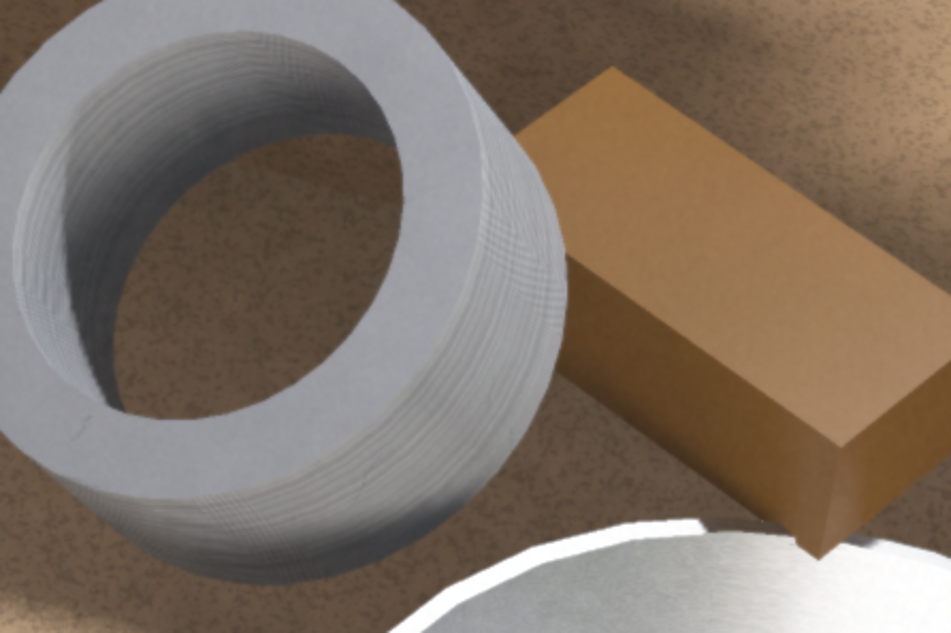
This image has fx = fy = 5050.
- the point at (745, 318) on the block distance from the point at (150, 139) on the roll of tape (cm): 11.7
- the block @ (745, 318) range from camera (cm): 92.5
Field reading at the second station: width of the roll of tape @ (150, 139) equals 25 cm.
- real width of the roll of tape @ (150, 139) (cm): 25
